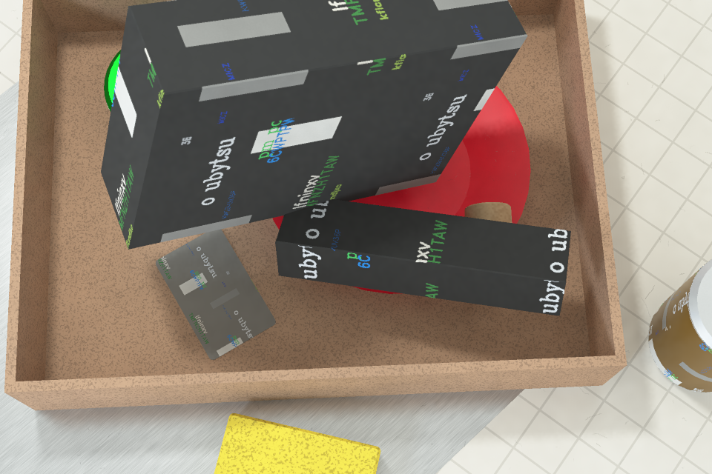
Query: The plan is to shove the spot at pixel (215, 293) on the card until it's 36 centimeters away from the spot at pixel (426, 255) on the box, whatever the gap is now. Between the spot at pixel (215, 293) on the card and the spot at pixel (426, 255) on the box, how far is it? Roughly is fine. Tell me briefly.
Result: Just about 17 centimeters.
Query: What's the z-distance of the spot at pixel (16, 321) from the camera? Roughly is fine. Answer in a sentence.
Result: It's roughly 74 centimeters from the lens.
